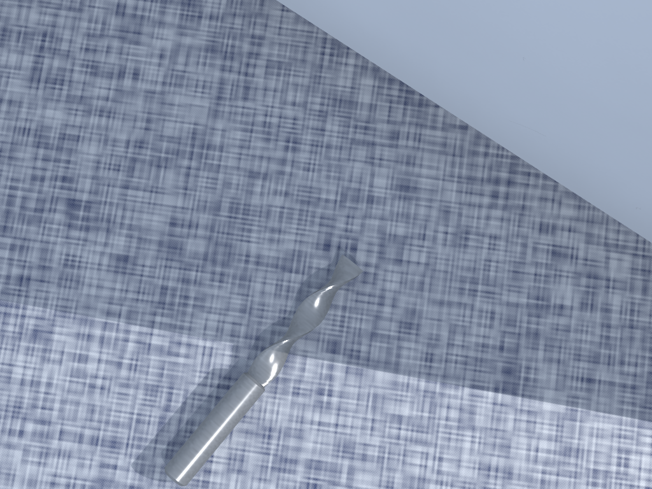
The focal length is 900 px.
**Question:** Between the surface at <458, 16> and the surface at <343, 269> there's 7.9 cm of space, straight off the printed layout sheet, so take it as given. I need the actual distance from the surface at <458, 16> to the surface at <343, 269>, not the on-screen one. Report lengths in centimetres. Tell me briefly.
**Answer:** It comes to 7.9cm.

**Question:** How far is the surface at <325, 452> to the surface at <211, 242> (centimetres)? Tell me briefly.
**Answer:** 6.8cm

